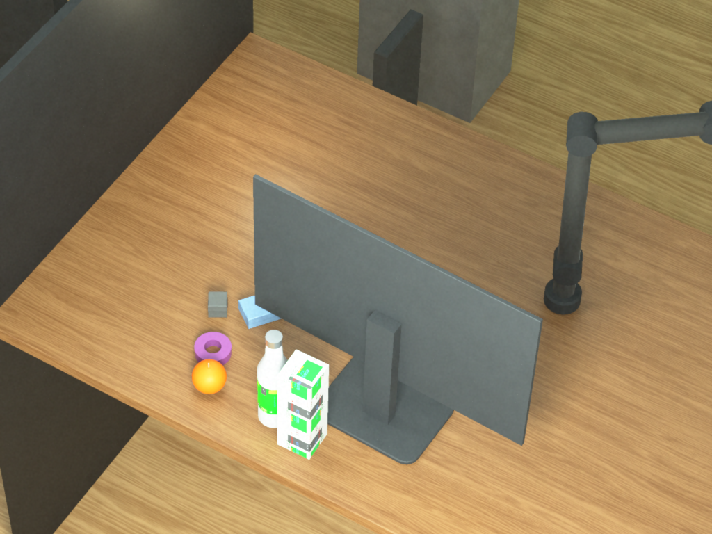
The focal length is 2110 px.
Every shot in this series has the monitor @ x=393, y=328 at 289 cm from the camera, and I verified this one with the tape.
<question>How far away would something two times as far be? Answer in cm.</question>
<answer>578 cm.</answer>
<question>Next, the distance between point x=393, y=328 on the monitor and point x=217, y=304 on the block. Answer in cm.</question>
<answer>37 cm.</answer>
